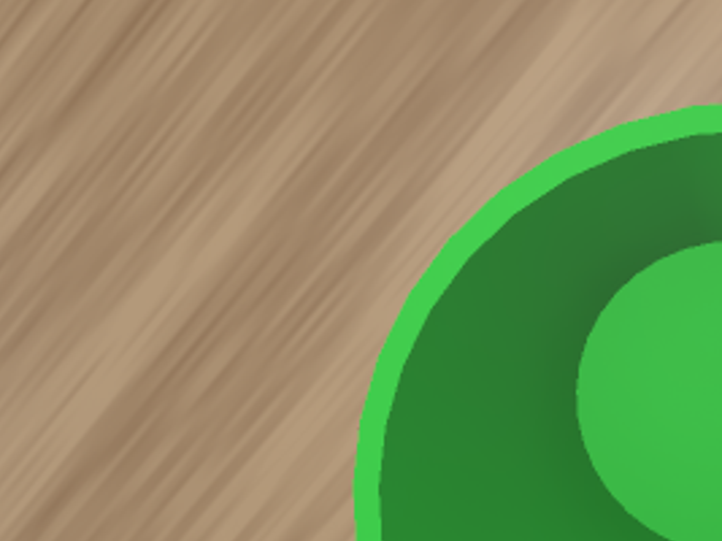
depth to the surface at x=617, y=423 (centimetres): 21.5
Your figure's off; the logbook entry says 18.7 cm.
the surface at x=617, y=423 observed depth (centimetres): 18.7
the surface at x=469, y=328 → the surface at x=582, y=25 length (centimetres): 7.6
